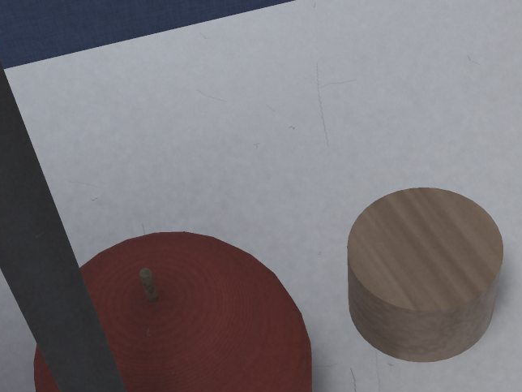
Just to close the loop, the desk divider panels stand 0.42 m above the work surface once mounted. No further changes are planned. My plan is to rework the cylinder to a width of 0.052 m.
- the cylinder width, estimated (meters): 0.04
